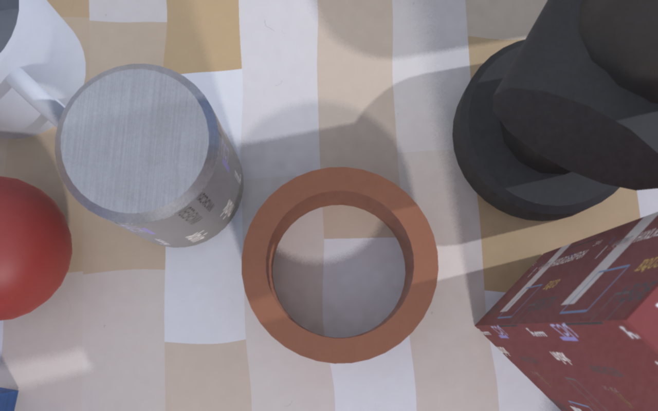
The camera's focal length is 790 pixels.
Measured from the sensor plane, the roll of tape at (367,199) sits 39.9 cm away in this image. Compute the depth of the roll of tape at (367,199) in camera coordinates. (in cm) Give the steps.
Distance = 39.9 cm (your figure)
Answer: 39.9 cm
